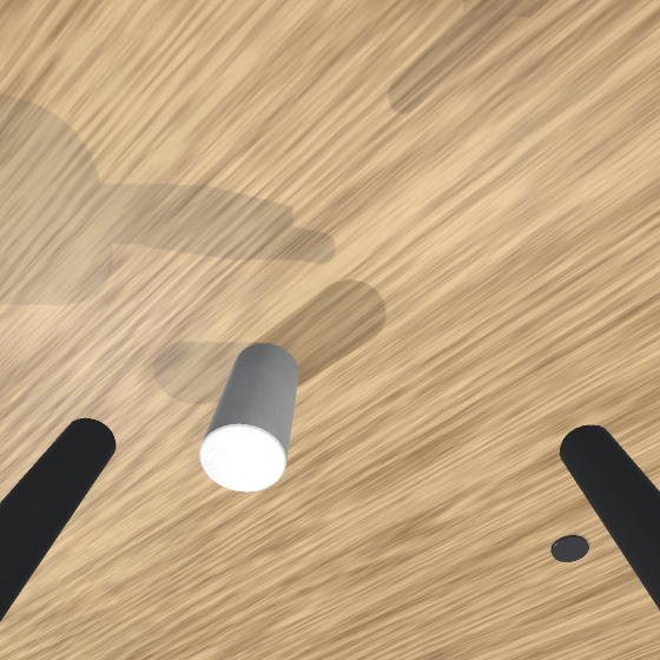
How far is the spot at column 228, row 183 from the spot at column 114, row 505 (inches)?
About 8.4 in apart.
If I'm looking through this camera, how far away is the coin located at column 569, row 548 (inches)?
I'd estimate 11.5 in.
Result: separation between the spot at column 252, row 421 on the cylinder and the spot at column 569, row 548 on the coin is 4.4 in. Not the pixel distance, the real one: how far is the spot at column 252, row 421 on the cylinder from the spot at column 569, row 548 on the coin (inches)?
You said it's 4.4 in.
